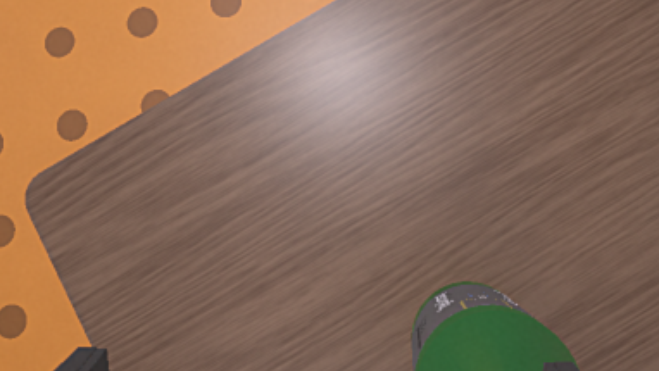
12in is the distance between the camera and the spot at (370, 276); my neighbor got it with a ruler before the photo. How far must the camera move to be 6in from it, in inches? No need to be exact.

6in

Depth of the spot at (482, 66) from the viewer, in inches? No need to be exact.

12in

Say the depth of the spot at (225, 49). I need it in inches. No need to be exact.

13in

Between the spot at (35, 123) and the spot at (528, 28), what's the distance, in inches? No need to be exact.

11in

